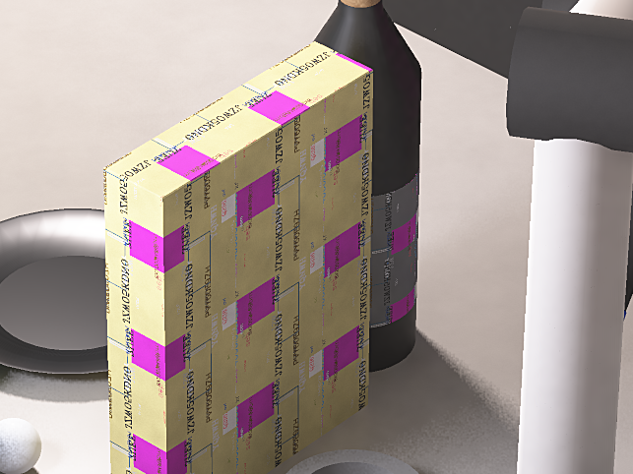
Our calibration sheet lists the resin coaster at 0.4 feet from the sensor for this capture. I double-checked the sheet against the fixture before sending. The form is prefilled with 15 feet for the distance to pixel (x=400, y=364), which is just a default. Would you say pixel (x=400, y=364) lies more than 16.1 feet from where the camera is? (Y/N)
N.
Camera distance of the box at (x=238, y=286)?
10.5 feet from the camera.
